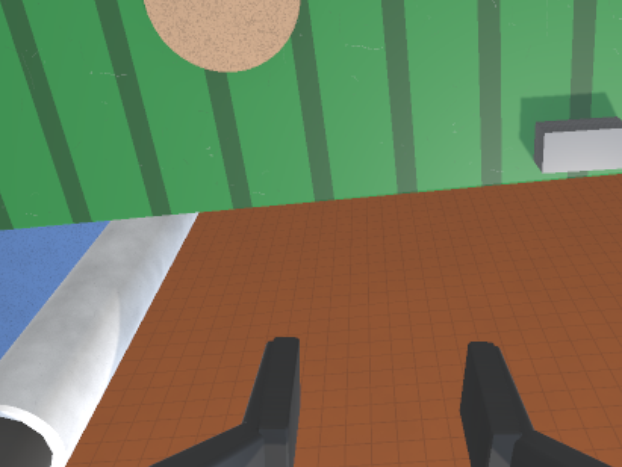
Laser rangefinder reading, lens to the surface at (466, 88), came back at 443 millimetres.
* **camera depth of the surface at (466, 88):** 443 millimetres
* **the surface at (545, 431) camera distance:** 782 millimetres
